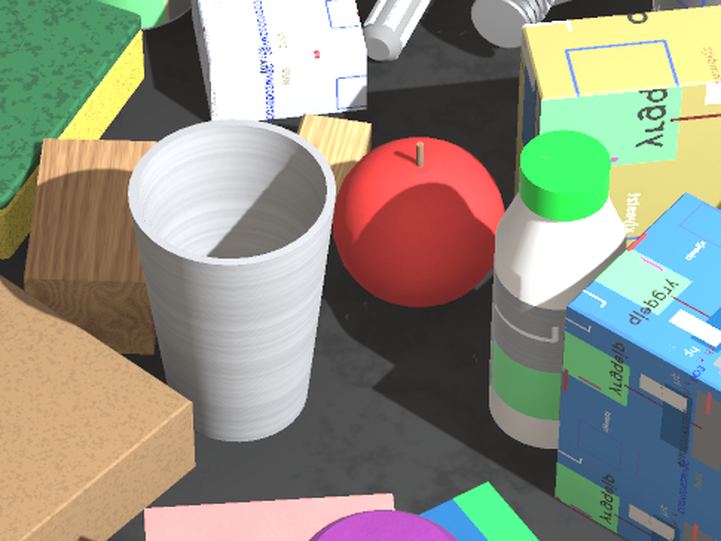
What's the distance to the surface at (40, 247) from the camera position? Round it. 4 feet
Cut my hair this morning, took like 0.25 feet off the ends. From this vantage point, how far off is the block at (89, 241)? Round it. 4 feet
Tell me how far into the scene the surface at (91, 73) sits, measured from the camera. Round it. 5 feet
